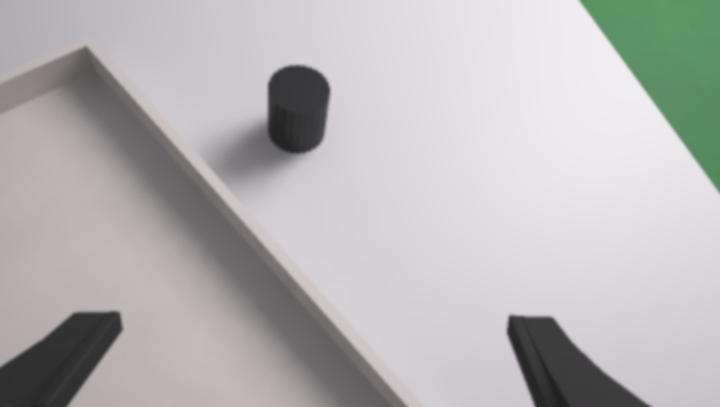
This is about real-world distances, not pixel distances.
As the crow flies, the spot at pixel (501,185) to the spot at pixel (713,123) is 13.1 centimeters.
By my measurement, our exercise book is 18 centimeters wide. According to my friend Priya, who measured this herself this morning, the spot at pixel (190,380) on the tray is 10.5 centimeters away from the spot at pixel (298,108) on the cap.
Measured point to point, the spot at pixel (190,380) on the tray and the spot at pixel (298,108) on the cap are 10.5 centimeters apart.
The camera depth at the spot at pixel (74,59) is 23.4 centimeters.
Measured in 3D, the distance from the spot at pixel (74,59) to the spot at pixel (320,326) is 14.9 centimeters.
